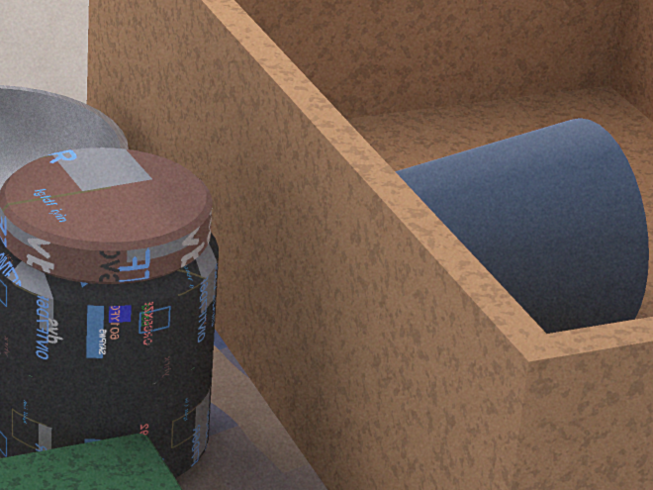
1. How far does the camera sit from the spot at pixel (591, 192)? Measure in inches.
31.3 inches
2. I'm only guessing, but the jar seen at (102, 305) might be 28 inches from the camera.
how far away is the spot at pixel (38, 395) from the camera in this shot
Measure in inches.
28.3 inches
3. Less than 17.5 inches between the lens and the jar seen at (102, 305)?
no
